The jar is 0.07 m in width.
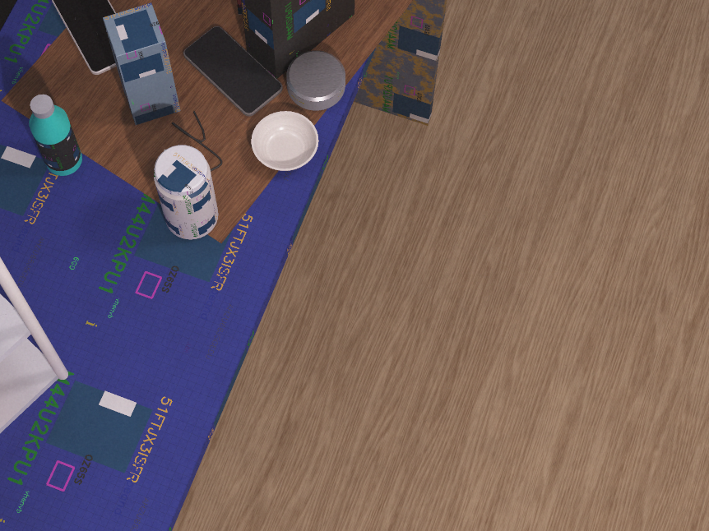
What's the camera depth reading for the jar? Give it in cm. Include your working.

Actual size = 7.0 cm (from the question)
Endpoints: (159, 198), (212, 185)
Size in the image = √((212 − 159)² + (198 − 185)²) = 55 px
Focal length ≈ 1340 px
Distance = focal length × actual size ÷ size in the image = 1340 × 7.0 ÷ 55 = 170.5 cm
